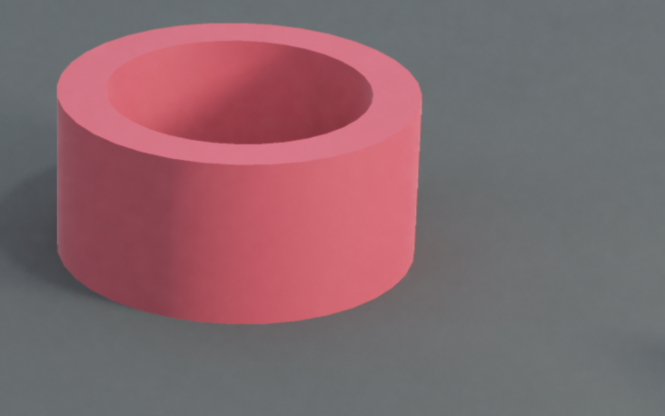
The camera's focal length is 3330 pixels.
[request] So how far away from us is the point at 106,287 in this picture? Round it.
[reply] Around 93 cm.
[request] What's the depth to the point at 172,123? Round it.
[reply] Estimated at 98 cm.
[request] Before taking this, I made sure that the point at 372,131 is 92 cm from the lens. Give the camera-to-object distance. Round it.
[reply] 92 cm from the camera.
